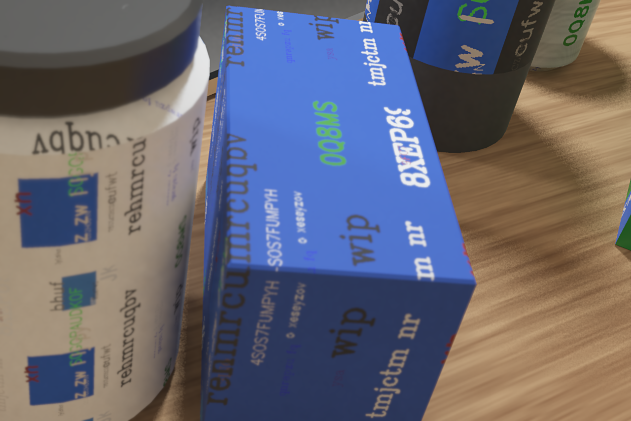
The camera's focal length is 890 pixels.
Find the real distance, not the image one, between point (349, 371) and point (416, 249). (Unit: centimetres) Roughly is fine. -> 4
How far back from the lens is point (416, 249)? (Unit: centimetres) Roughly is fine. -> 22
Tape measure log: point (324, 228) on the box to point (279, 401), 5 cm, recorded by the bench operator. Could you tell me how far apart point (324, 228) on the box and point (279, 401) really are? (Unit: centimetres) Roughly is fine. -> 5
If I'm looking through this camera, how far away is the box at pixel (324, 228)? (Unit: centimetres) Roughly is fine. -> 21
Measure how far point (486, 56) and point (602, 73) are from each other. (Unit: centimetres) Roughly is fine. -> 13
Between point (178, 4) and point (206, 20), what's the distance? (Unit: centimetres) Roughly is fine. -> 22
